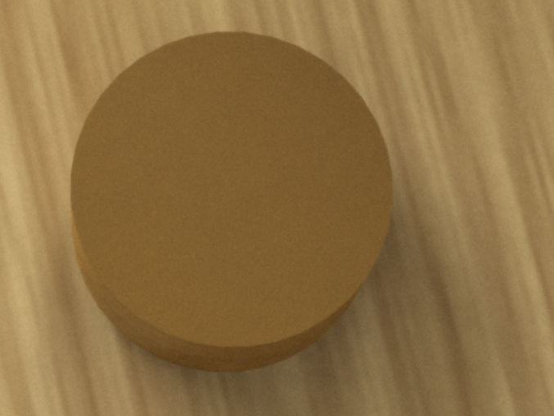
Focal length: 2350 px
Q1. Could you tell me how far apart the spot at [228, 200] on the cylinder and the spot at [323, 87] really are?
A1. ~23 mm.

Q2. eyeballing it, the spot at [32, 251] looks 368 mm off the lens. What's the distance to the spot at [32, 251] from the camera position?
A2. ~379 mm.

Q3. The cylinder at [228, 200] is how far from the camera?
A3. ~357 mm.

